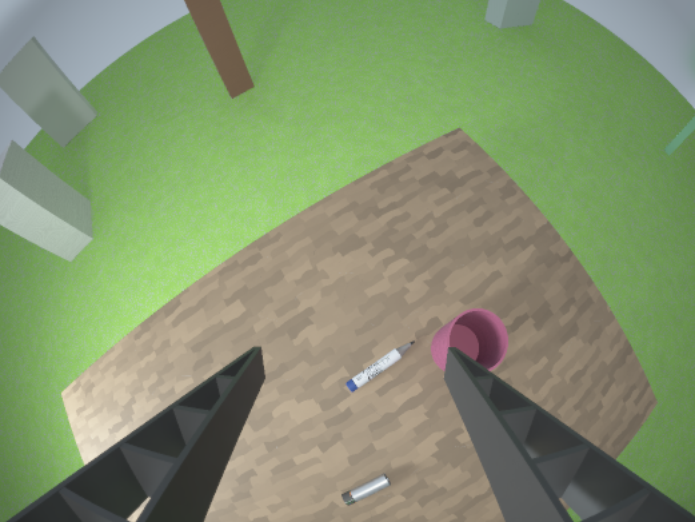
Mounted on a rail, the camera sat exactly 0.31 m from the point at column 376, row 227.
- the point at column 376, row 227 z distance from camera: 0.31 m
